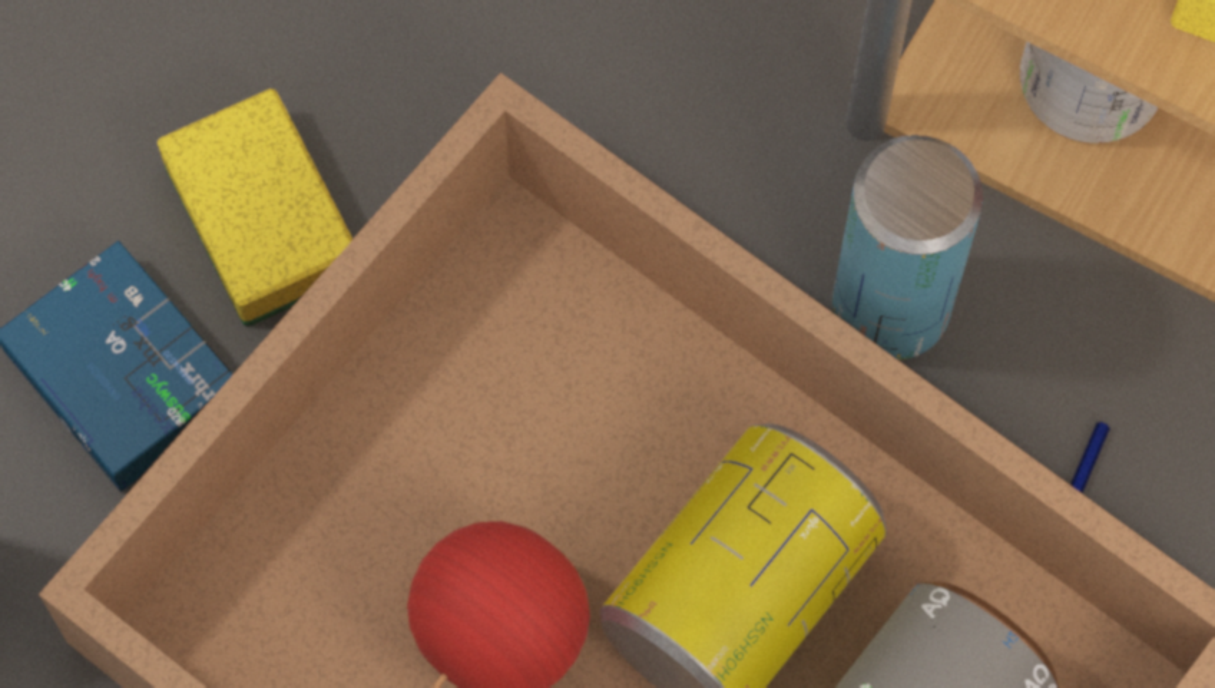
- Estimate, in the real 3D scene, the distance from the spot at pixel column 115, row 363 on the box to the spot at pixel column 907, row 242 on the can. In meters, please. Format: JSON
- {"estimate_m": 0.35}
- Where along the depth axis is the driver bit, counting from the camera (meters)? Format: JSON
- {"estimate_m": 1.4}
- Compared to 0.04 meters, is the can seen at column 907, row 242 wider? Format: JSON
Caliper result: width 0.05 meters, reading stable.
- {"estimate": true}
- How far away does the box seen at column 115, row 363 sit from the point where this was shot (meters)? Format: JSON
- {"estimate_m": 1.35}
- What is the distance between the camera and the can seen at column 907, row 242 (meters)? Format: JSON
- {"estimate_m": 1.26}
